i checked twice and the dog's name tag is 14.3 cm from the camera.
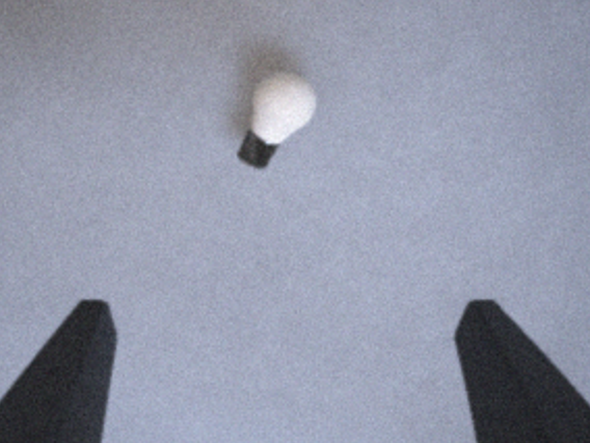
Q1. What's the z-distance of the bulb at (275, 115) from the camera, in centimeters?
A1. 15.2 cm.

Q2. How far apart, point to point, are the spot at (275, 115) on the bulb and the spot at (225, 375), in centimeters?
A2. 16.5 cm.

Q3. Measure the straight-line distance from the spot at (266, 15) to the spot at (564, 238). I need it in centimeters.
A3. 17.3 cm.

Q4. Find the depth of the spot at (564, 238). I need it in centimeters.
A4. 22 cm.

